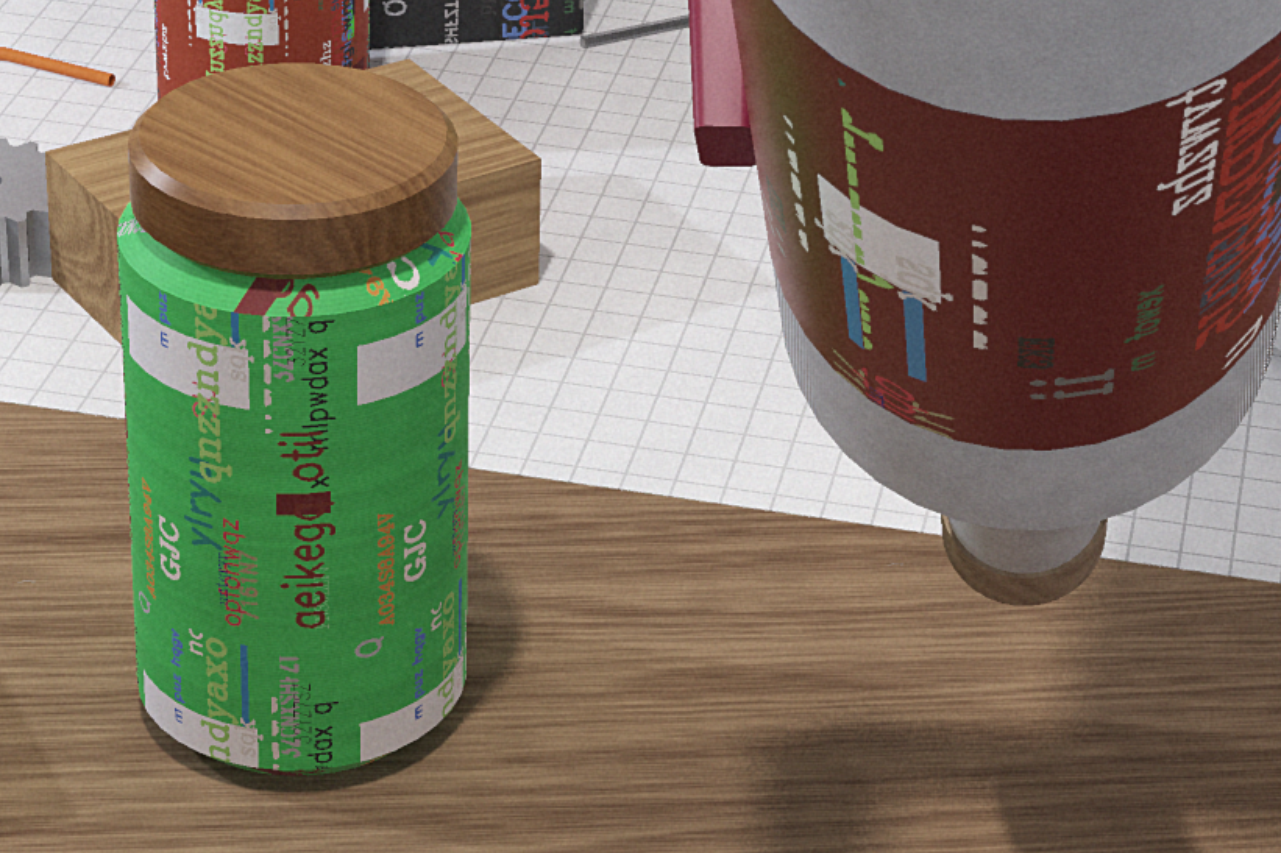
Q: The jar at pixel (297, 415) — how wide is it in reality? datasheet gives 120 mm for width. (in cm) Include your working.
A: Real size ≈ 12.0 cm (given)
So the width is 12.0 cm.
